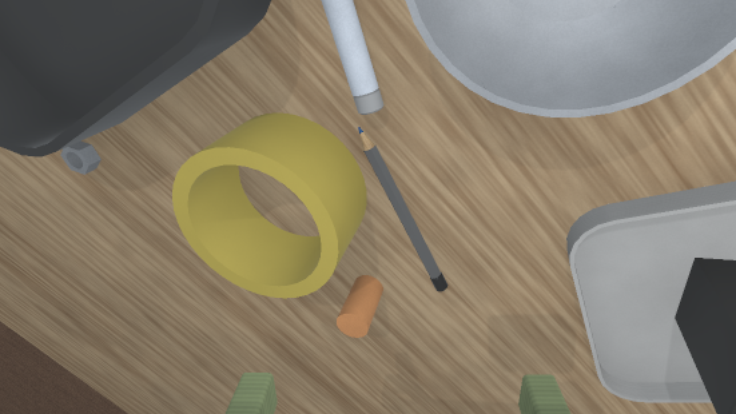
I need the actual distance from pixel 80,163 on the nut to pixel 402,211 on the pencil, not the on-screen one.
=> about 23.1 cm
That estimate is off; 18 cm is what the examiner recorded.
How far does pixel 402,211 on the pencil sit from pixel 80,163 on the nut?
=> 18 cm
